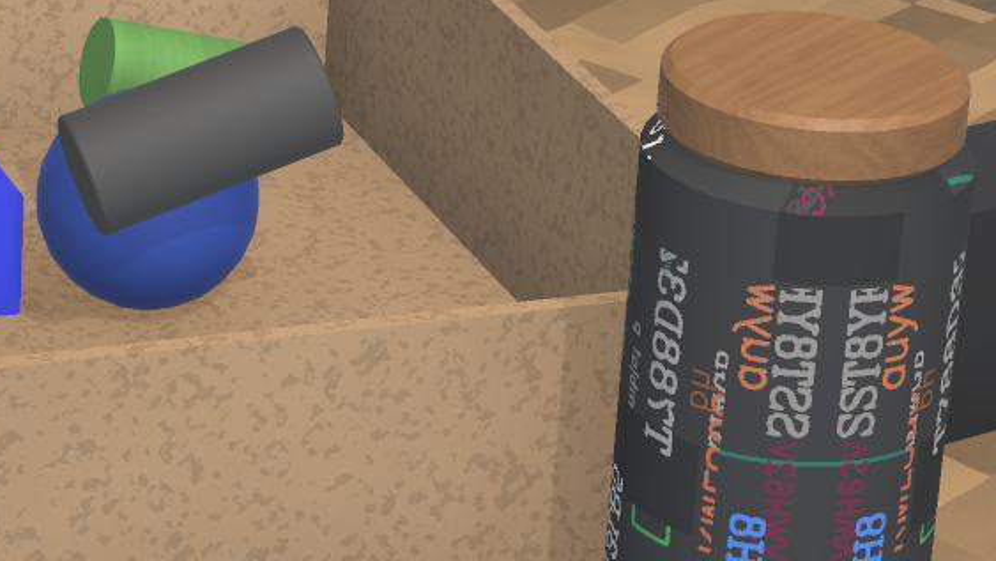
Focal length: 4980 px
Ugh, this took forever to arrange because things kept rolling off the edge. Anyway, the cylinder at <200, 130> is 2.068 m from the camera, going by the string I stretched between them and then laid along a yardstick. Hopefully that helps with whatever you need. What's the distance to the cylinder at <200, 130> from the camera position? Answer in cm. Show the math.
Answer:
Distance = 206.8 cm (your figure)
So the depth is 206.8 cm.
